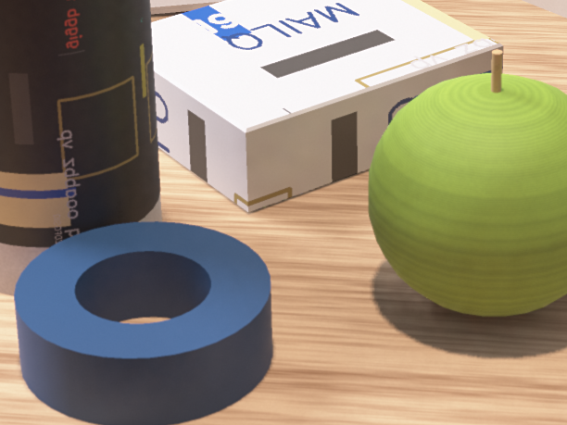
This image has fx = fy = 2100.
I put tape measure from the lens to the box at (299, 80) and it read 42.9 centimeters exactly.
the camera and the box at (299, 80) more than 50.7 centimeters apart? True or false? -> false
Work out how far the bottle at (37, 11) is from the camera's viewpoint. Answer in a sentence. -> The camera is 36.5 centimeters from the bottle at (37, 11).
